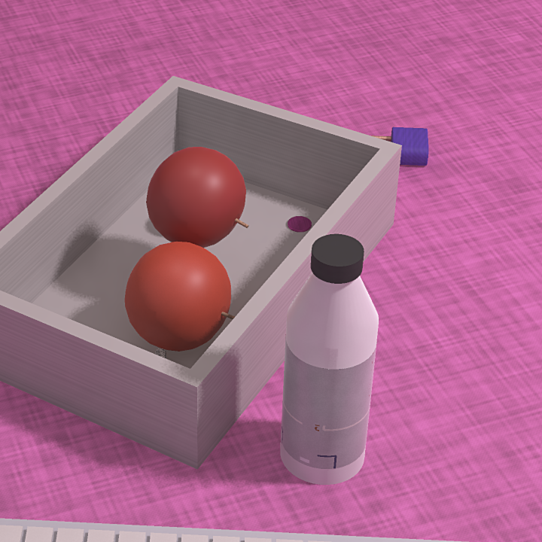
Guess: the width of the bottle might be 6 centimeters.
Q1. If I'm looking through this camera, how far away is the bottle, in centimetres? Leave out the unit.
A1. 84.5

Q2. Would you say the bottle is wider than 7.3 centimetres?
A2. No.

